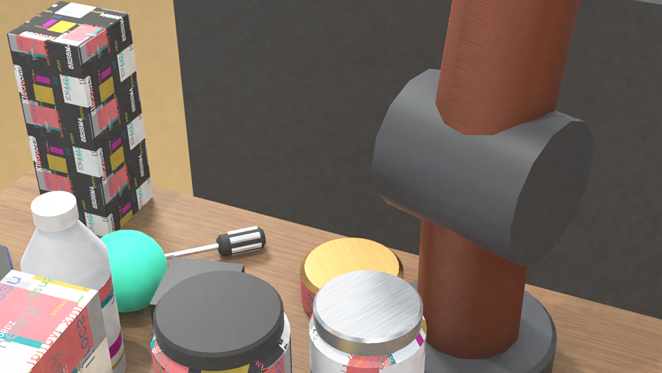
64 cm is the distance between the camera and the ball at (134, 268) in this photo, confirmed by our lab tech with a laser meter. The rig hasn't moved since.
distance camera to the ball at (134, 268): 64 cm
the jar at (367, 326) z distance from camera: 51 cm
